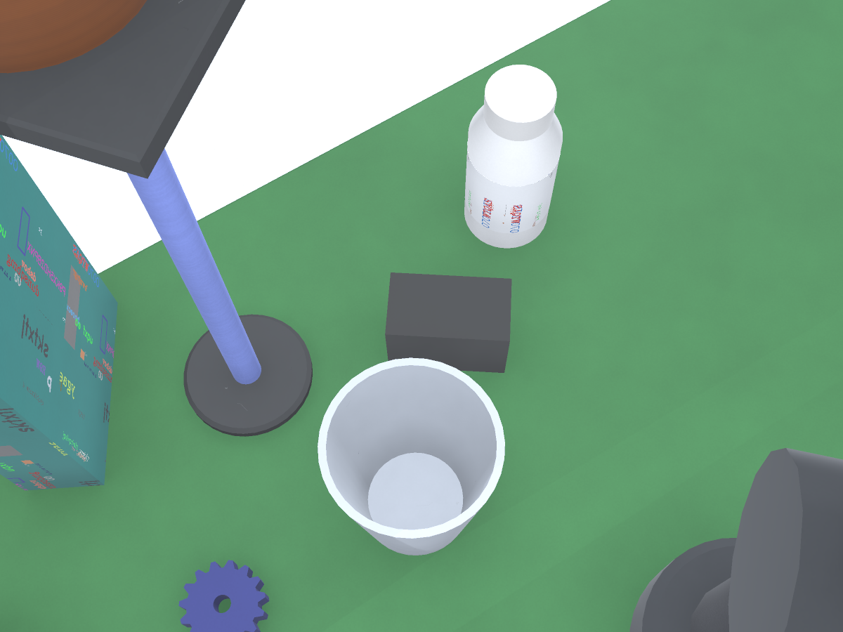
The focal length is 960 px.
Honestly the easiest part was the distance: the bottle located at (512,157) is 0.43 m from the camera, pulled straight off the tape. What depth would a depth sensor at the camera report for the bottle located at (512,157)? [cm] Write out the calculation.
Depth ≈ 43.0 cm (as stated)
Answer: 43.0 cm
